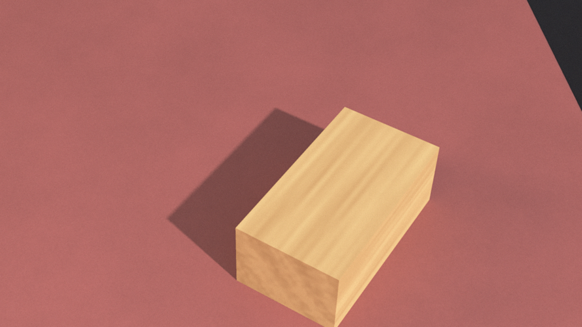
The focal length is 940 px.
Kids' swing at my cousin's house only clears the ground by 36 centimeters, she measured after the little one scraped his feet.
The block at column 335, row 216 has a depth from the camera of 28 centimeters.
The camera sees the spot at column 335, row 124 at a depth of 31 centimeters.
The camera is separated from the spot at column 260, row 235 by 28 centimeters.
